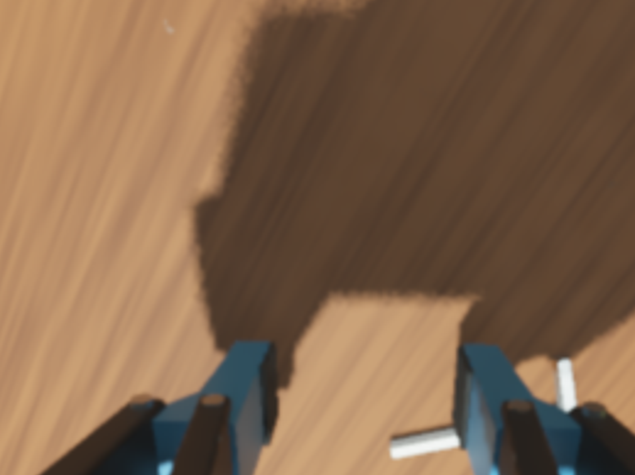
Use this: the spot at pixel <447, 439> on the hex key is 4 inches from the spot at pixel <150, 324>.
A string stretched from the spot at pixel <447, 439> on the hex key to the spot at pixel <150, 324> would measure 4 inches.
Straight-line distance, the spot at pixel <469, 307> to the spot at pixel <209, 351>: 3 inches.
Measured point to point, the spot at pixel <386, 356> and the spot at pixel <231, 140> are 3 inches apart.
